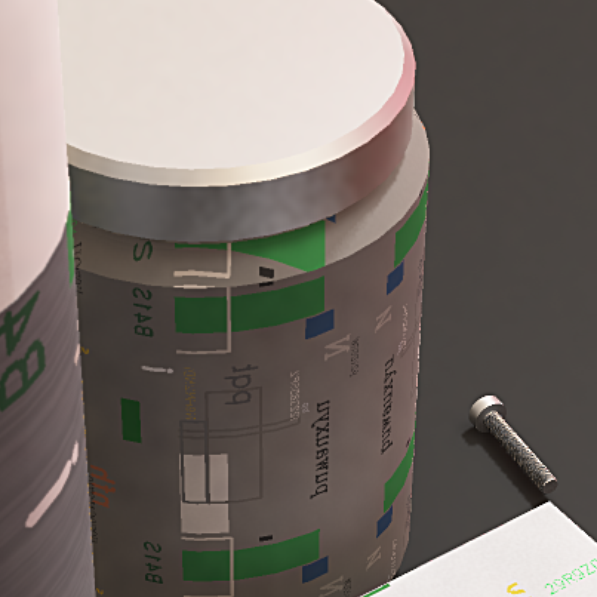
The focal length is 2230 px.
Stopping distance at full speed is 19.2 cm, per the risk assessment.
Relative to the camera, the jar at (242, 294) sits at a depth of 36.4 cm.
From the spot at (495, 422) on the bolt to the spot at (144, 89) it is 13.5 cm.
